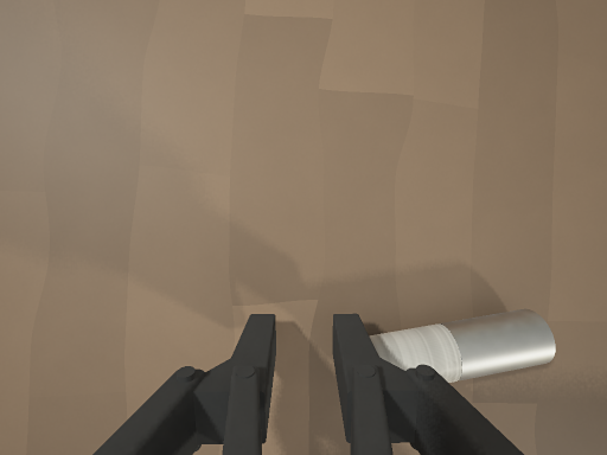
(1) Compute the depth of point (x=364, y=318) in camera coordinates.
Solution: 140 mm
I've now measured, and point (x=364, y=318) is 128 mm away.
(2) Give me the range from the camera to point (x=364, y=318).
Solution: 128 mm
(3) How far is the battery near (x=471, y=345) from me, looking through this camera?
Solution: 114 mm
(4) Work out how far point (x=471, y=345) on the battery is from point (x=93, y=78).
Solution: 152 mm
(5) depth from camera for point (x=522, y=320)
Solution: 120 mm
